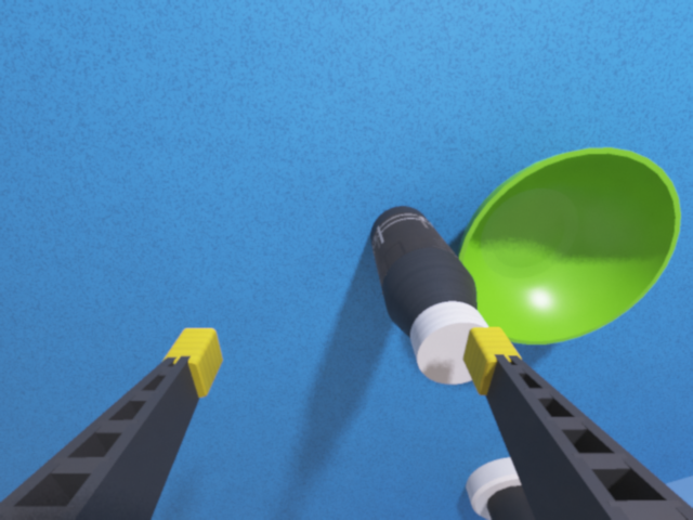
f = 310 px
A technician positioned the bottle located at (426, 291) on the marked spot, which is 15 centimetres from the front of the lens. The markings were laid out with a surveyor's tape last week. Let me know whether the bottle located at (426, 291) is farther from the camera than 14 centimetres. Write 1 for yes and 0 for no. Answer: 1
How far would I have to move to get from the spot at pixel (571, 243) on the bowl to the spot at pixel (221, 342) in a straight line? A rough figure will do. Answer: 33 centimetres
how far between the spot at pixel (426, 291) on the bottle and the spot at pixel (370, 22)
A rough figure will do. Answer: It comes to 18 centimetres.
